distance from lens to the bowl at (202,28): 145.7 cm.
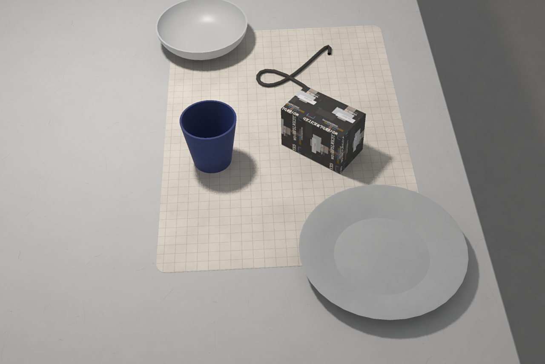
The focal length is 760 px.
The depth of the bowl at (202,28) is 145.7 cm.
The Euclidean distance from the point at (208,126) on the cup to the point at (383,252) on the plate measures 34.7 cm.
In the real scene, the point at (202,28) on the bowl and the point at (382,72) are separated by 35.8 cm, point to point.
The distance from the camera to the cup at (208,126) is 122.1 cm.
